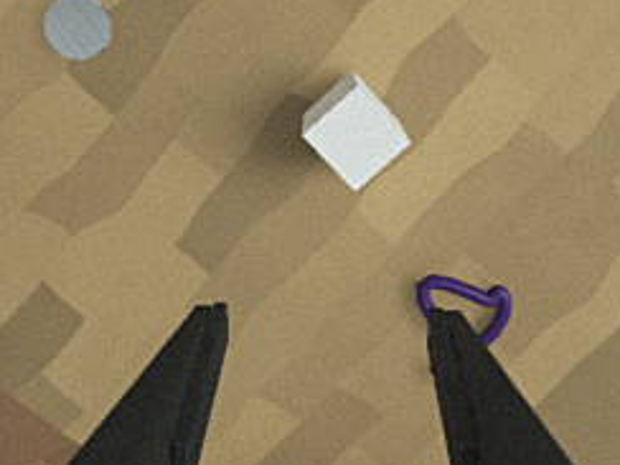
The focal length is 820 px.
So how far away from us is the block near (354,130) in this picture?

22.9 cm.

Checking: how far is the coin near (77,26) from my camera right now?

24.5 cm.

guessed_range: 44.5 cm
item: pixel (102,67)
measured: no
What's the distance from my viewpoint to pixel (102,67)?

25.1 cm.

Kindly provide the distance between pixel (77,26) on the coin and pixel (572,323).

19 cm.

